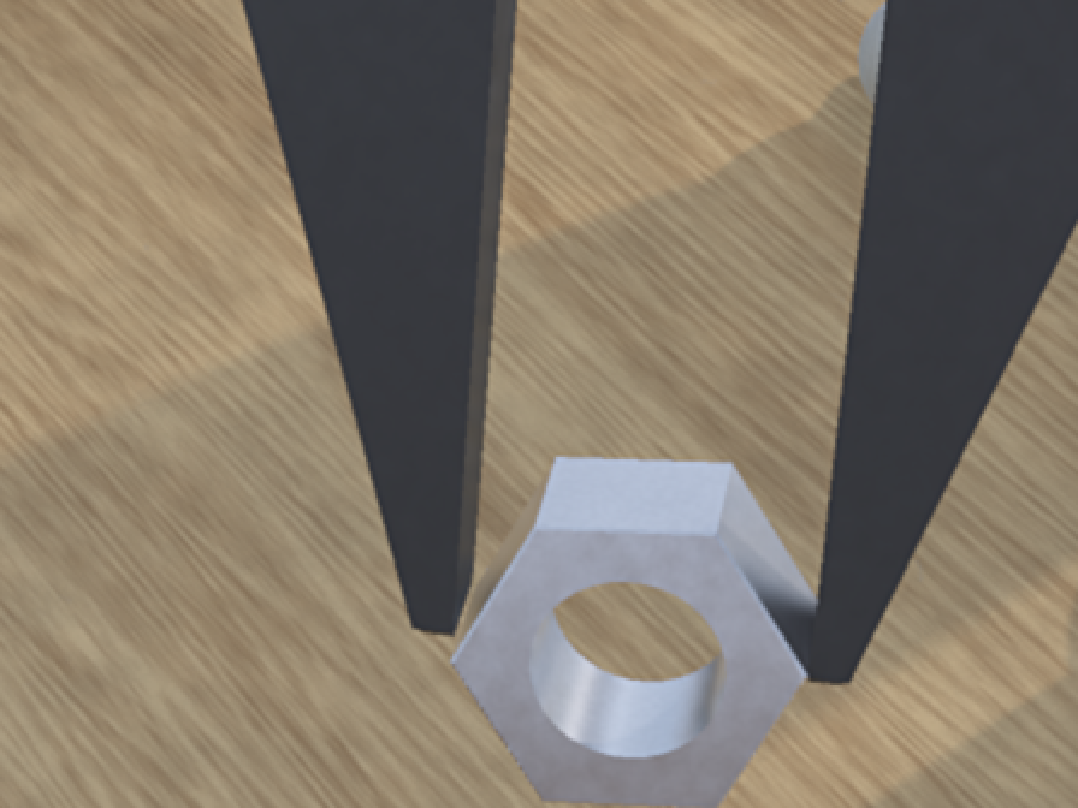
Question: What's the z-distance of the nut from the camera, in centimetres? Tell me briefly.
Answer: Depth: 44 centimetres.

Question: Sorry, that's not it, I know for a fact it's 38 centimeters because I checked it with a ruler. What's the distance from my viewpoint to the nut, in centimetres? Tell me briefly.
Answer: The camera is 38 centimetres from the nut.

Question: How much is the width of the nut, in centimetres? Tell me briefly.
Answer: 3.1 centimetres wide.

